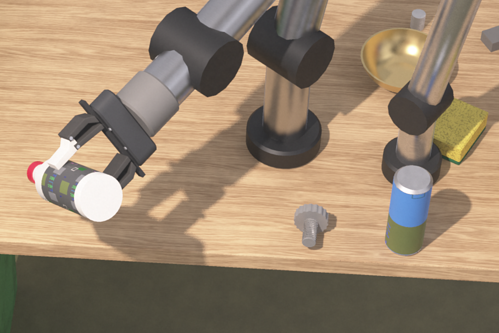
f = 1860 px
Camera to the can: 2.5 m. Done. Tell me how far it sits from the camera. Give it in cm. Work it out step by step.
Depth = 250.0 cm (from the question)
No estimate is needed, so the answer is 250.0 cm.
